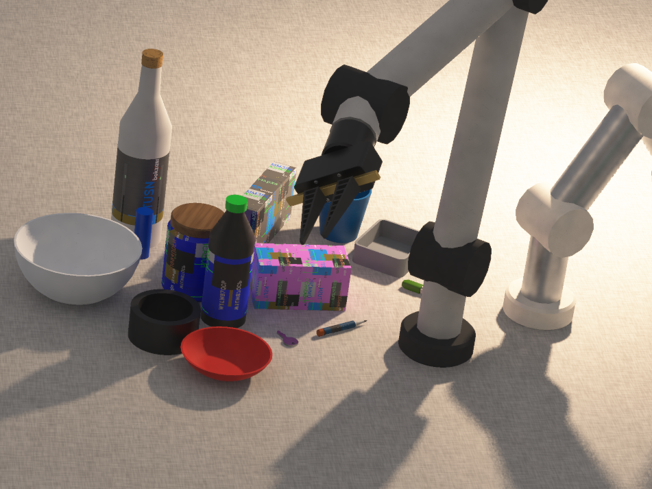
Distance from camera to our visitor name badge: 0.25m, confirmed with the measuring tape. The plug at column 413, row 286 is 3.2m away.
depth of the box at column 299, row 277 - 3.1m
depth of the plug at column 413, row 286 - 3.2m
